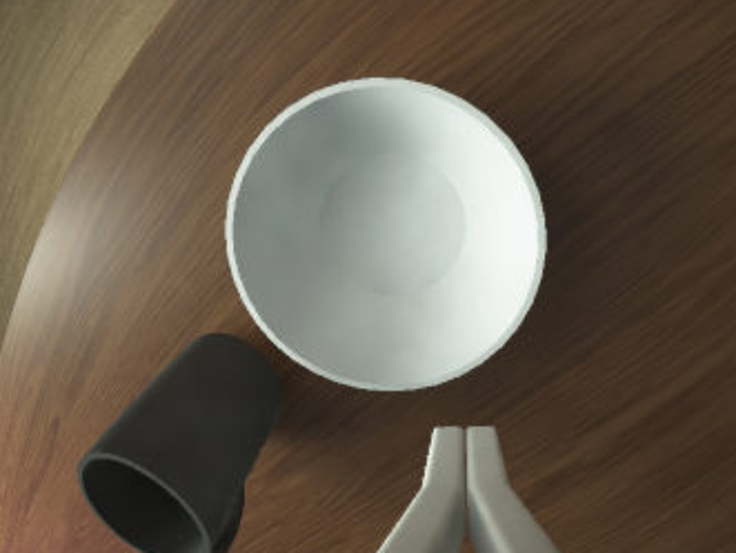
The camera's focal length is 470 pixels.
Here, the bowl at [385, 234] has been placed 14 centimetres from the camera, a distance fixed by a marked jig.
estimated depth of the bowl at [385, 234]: 14 centimetres.
